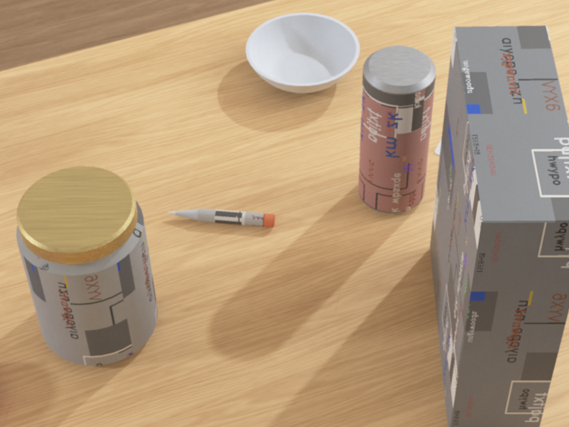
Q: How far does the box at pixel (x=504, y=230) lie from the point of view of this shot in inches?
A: 25.9
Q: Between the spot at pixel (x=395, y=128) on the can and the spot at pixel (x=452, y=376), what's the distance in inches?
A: 7.7
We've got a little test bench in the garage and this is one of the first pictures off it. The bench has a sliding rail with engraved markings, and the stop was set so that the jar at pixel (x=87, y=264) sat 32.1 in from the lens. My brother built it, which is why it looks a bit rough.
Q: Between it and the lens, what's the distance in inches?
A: 32.1
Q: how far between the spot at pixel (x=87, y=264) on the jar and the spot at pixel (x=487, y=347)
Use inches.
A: 10.7
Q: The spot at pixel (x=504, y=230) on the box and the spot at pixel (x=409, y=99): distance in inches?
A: 9.2
